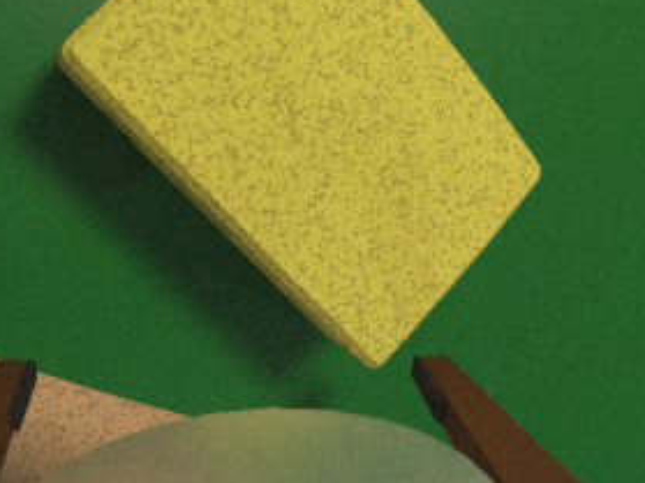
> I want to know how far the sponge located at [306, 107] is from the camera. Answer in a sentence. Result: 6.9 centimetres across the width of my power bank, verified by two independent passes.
The distance between the lens and the sponge located at [306, 107] is 14.6 centimetres.
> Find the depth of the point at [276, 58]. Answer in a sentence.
The depth of the point at [276, 58] is 14.1 centimetres.
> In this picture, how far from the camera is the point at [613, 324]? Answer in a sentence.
The range from the camera to the point at [613, 324] is 24.9 centimetres.
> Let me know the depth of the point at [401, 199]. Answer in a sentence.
In camera coordinates, the point at [401, 199] has a depth of 15.9 centimetres.
